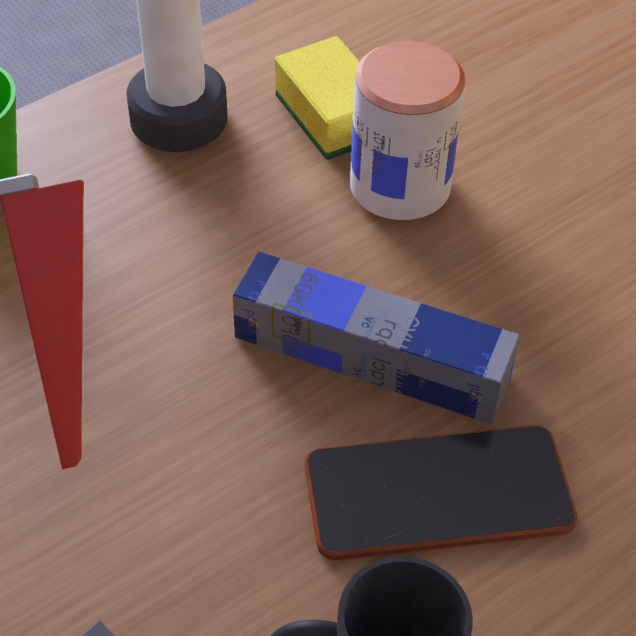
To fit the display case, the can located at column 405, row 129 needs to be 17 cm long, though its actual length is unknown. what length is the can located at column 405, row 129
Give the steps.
Distance ≈ 90.3 cm
Edges: (392, 219), (414, 42)
Span in the image = sqrt((414 - 392)^2 + (219 - 42)^2) = 178 px
Focal length ≈ 1290 px
Real span = distance * span in the image / focal length = 90.3 * 178 / 1290 = 12.5 cm
